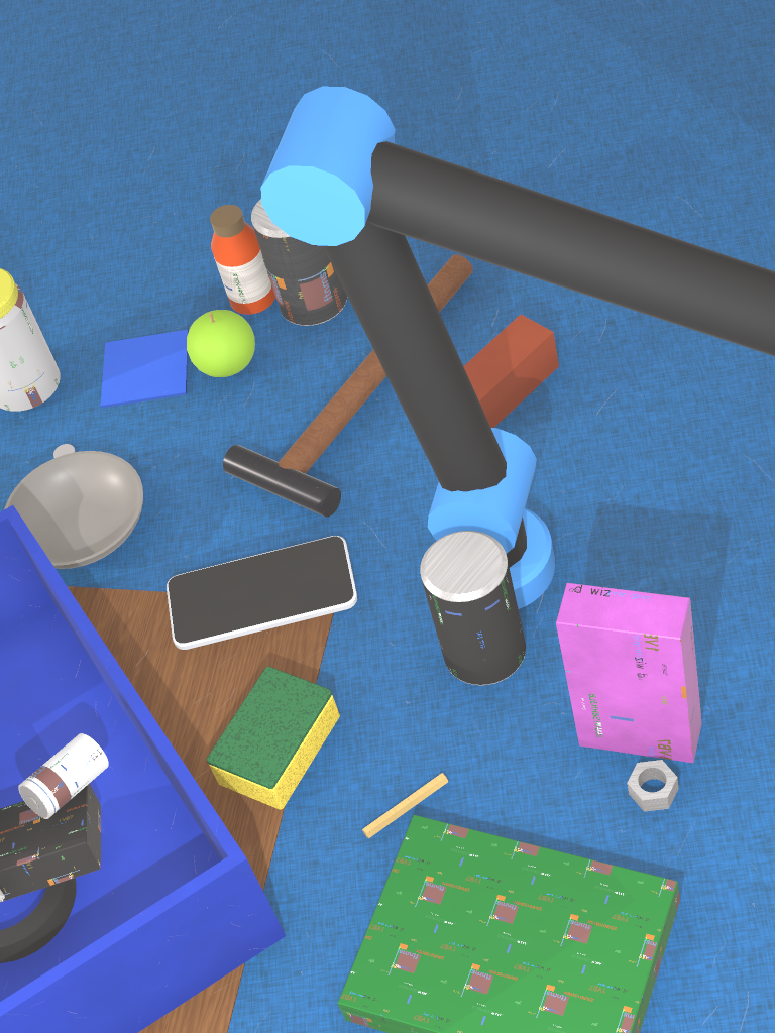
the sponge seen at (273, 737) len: 0.3 feet
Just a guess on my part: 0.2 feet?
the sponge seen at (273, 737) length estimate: 0.3 feet
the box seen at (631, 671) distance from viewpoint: 4.3 feet
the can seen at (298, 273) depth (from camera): 5.6 feet
